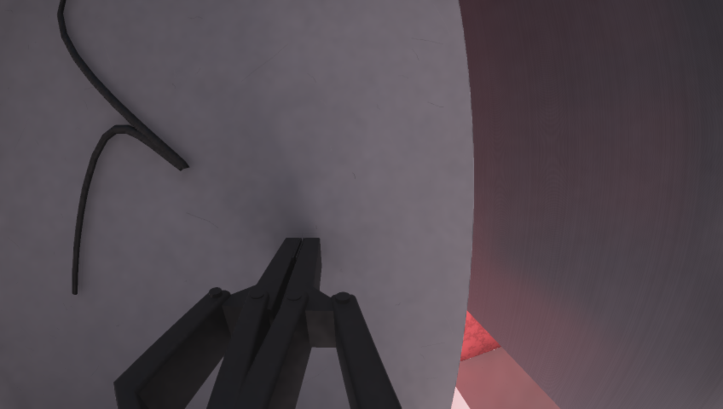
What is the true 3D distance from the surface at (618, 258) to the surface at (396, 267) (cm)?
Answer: Just about 36.1 cm.
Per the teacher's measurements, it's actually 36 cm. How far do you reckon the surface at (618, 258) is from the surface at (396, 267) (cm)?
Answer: The stated value is 36 cm.
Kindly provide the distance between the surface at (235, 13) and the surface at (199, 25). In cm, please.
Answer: I get 1.9 cm.
